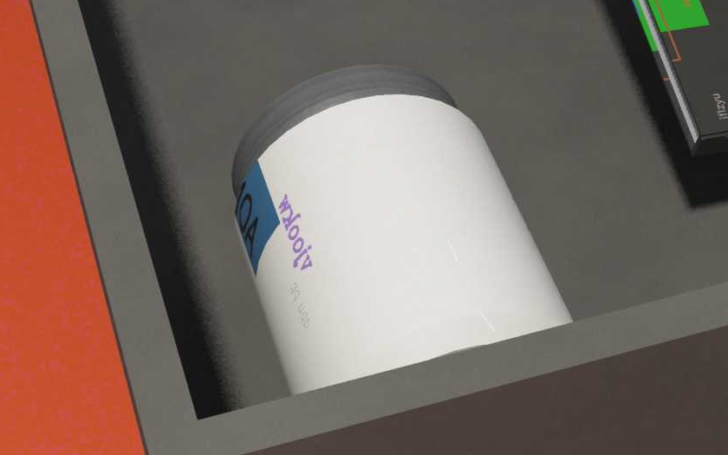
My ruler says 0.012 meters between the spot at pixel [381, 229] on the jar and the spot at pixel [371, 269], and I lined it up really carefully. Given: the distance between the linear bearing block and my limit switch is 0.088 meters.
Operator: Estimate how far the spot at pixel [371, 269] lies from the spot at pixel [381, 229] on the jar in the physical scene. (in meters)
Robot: 0.012 meters.
